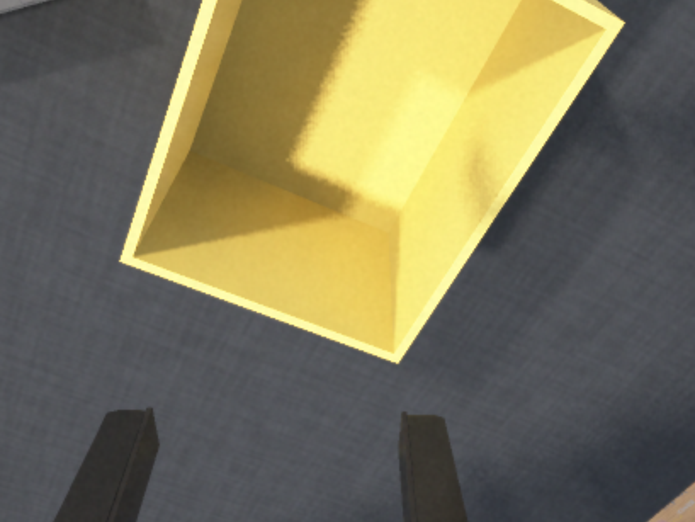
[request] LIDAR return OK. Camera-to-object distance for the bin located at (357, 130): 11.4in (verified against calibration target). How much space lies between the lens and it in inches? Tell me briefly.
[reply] It's 11.4in away.
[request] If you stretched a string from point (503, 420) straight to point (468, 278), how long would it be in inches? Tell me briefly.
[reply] I get 4.1in.
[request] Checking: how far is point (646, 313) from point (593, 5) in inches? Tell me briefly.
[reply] 8.2in
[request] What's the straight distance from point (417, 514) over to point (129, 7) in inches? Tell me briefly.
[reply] Straight line: 9.3in.
